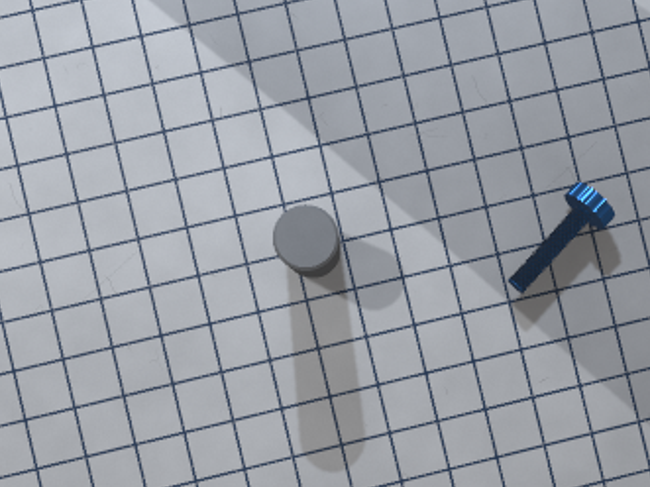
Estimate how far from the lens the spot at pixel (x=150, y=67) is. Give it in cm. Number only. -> 42.8
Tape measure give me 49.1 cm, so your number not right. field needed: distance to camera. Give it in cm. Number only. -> 49.1
